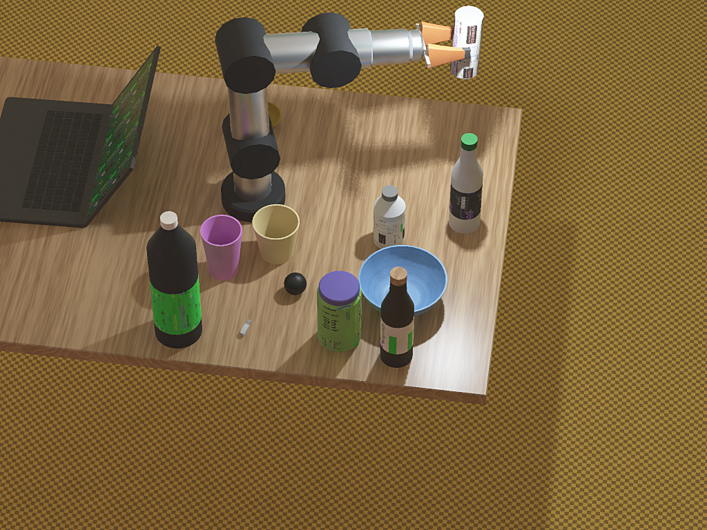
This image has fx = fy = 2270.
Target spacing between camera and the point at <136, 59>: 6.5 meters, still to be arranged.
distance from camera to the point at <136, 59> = 5.7 meters
